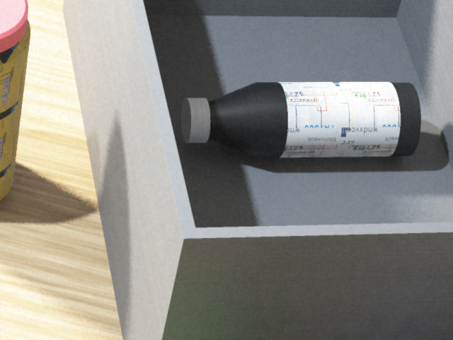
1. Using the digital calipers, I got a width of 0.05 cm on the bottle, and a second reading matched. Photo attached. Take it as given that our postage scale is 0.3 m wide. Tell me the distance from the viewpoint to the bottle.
1.22 m.
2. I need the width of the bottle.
0.05 cm can't be right. It looks like about 0.05 m.
